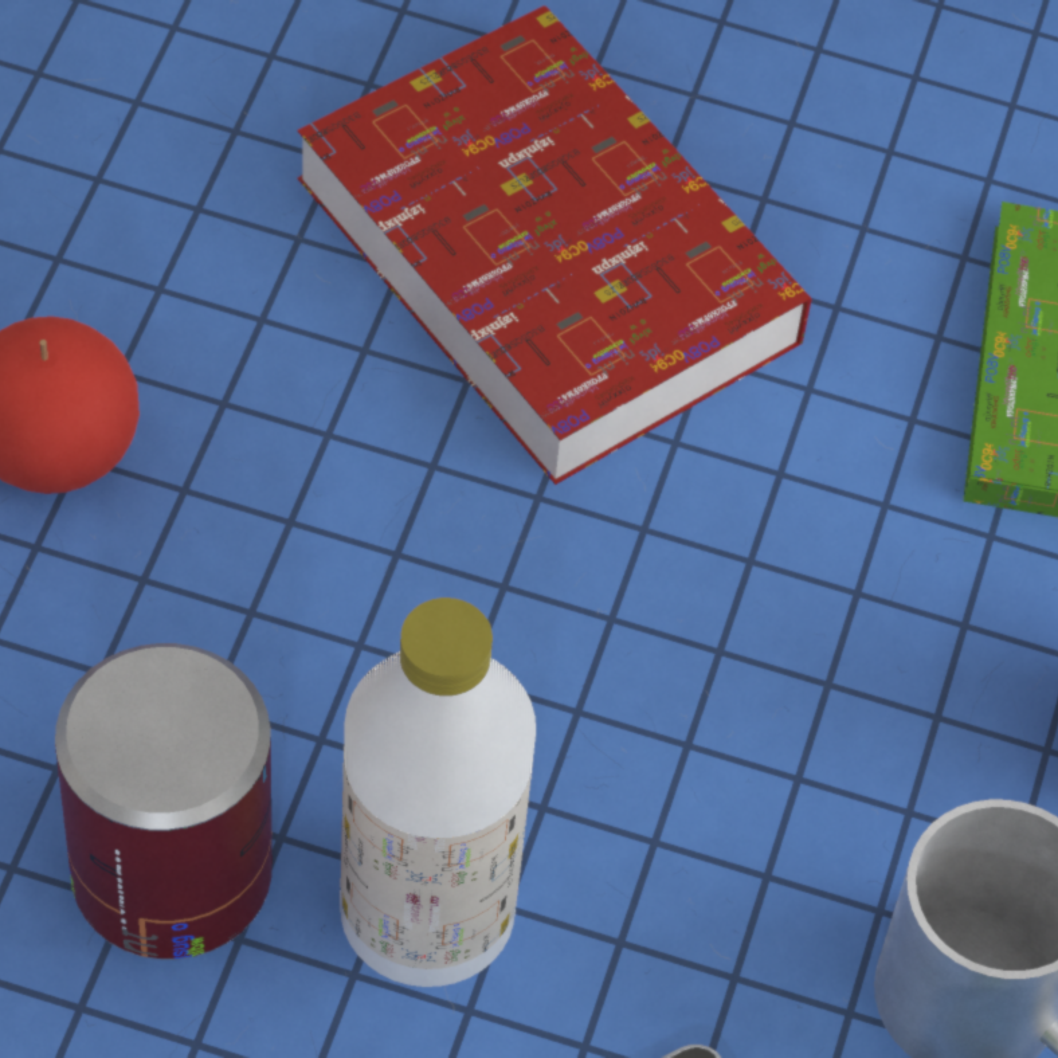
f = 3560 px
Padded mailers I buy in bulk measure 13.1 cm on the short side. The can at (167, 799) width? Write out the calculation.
Depth: about 123.4 cm
Edges: (61, 802), (269, 800)
Size in the image = sqrt((269 - 61)^2 + (802 - 800)^2) = 208 px
Physical size = depth * size in the image / focal length = 123.4 * 208 / 3560 = 7.2 cm
